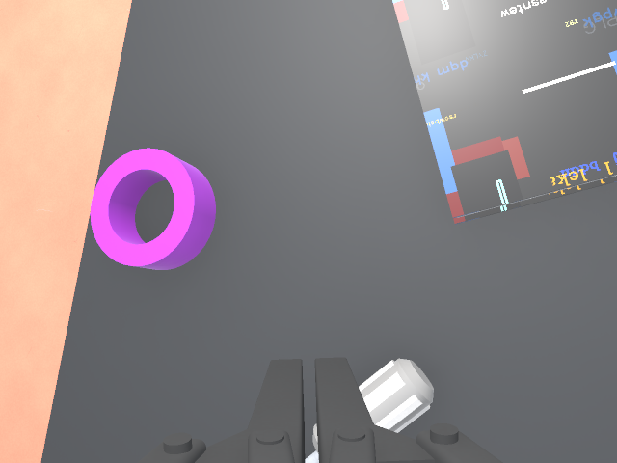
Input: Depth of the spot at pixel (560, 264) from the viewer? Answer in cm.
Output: ~19.7 centimetres.
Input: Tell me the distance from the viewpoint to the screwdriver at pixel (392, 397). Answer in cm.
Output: ~18.9 centimetres.
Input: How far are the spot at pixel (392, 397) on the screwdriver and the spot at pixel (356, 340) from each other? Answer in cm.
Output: ~3.1 centimetres.
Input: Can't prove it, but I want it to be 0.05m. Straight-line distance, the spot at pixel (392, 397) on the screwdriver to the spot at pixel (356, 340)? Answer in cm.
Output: ~3.1 centimetres.
